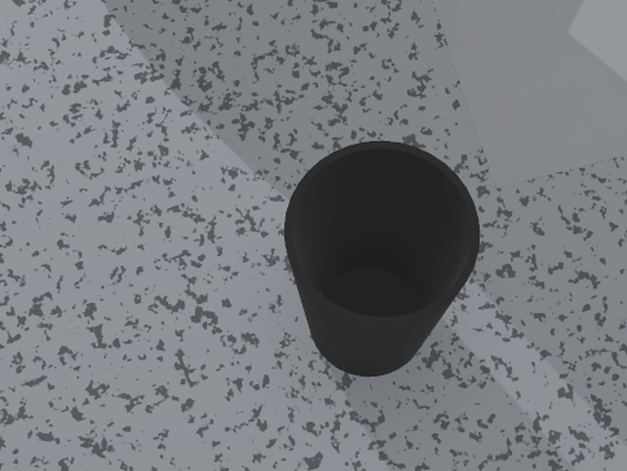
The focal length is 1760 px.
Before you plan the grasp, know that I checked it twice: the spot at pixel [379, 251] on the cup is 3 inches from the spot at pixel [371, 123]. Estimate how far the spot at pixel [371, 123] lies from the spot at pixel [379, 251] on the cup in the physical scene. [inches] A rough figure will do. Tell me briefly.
It comes to 3 inches.

